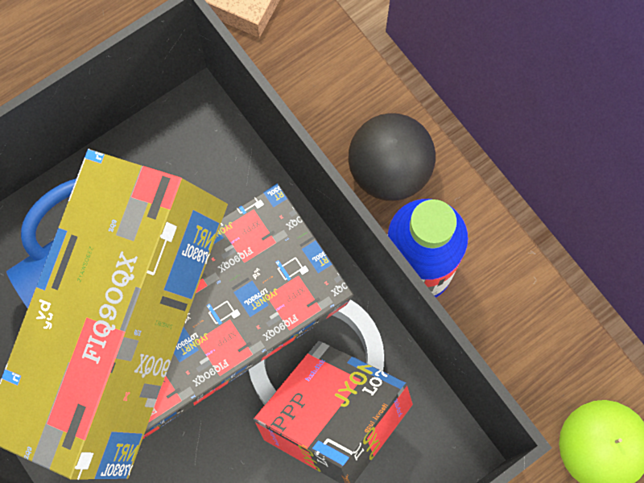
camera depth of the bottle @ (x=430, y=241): 70.3 centimetres
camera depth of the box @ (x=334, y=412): 72.2 centimetres
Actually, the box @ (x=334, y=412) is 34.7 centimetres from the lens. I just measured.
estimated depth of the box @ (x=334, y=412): 34.7 centimetres
